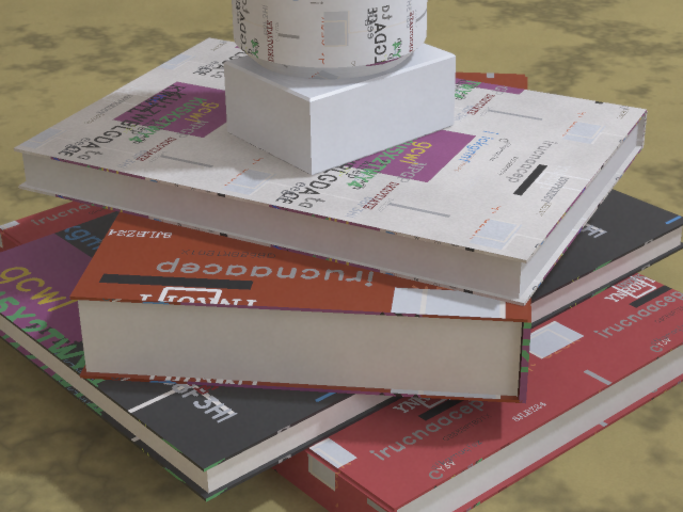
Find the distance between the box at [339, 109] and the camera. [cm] 40.3 centimeters
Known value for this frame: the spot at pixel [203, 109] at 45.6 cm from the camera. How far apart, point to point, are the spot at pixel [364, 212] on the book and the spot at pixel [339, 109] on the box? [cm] 3.8 centimeters
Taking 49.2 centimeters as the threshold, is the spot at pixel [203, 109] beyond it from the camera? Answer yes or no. no
